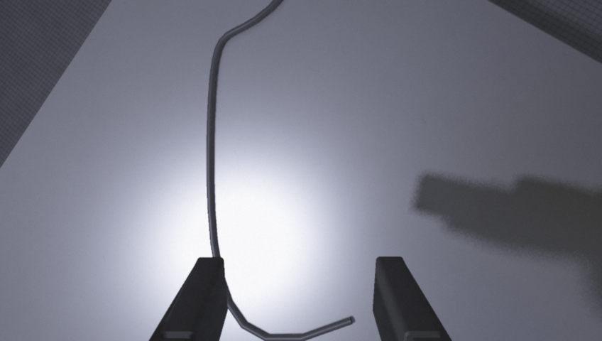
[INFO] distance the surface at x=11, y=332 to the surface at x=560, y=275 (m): 0.451
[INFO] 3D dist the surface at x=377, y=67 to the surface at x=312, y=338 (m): 0.214
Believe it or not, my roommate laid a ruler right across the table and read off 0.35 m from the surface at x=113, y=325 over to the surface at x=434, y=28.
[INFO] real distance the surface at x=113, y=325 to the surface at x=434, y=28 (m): 0.35
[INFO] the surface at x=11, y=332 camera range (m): 0.323
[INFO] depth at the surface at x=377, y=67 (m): 0.28
